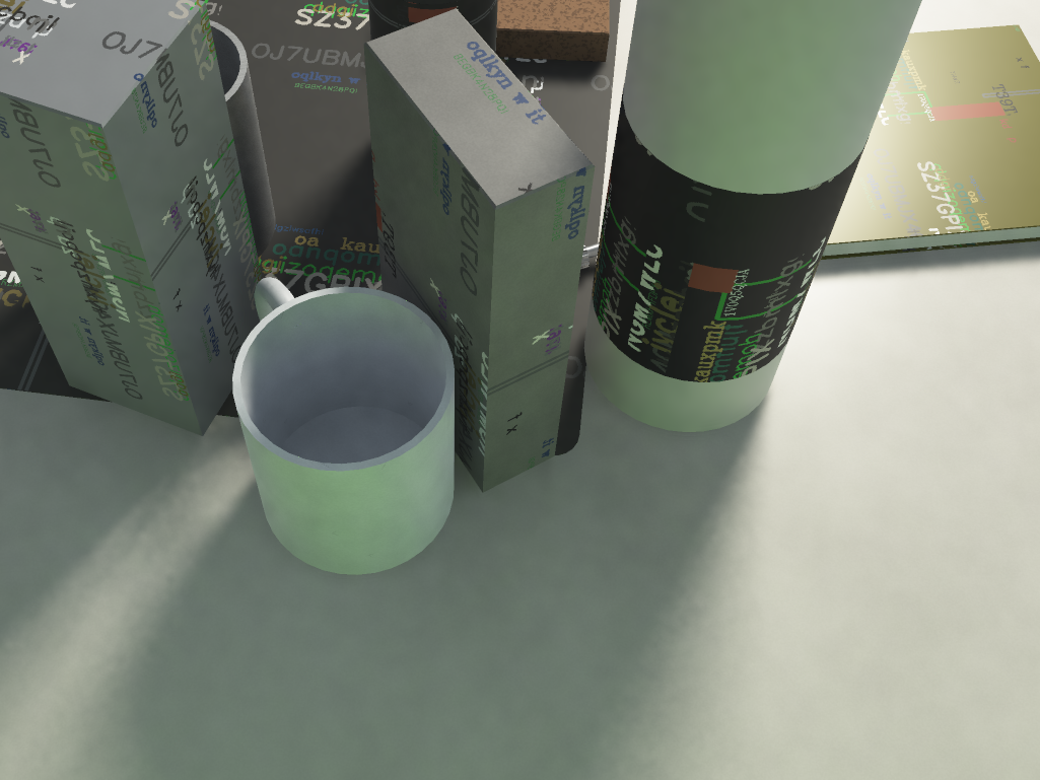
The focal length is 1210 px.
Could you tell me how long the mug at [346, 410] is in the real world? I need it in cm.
11.7 cm
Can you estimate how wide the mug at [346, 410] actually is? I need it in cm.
7.8 cm
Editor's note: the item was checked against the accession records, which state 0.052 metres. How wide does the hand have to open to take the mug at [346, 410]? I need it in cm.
5.2 cm
